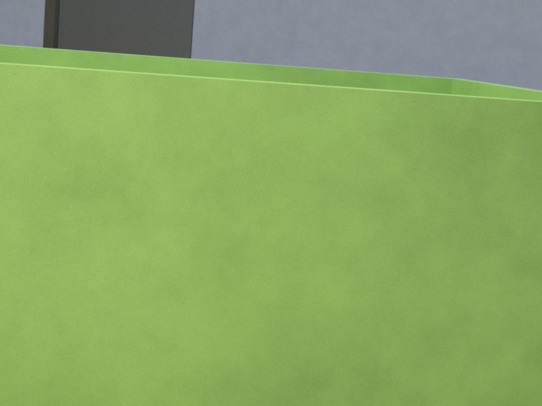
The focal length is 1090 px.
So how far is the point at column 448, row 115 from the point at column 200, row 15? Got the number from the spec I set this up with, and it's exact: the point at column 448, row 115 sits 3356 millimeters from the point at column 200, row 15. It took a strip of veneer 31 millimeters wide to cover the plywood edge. 3356 millimeters
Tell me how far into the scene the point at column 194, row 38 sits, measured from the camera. 3736 millimeters
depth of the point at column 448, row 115 432 millimeters
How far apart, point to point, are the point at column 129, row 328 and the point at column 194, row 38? 3379 millimeters
